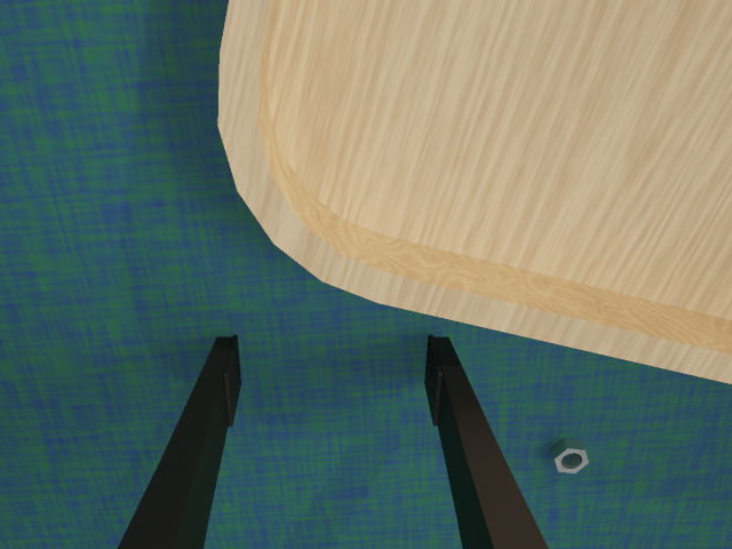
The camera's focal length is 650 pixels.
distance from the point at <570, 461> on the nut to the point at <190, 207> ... 13.9 centimeters
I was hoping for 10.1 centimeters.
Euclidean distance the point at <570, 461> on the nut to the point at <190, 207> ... 13.9 centimeters
